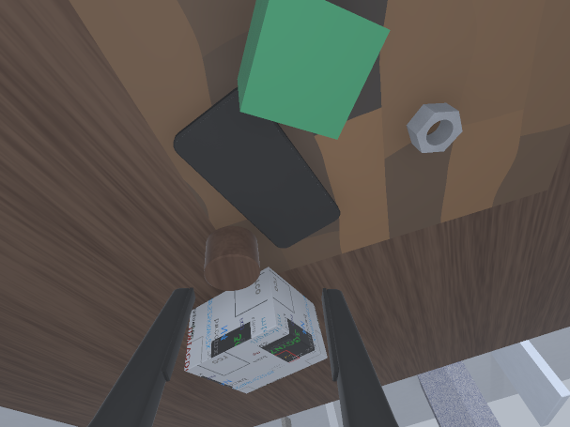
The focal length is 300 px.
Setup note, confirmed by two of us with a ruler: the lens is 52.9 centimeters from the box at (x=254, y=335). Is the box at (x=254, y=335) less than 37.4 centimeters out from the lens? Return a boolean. False
